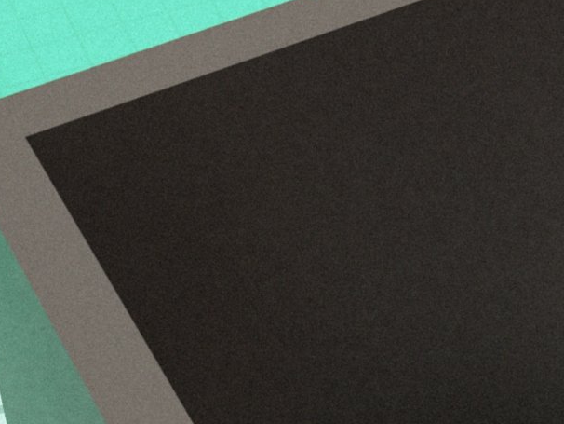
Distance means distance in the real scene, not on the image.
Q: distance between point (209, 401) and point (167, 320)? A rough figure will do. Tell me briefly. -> Roughly 1 in.
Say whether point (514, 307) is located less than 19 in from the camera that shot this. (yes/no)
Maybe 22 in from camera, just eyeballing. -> Yes
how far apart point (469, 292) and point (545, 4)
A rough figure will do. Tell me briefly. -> 3 in or so.
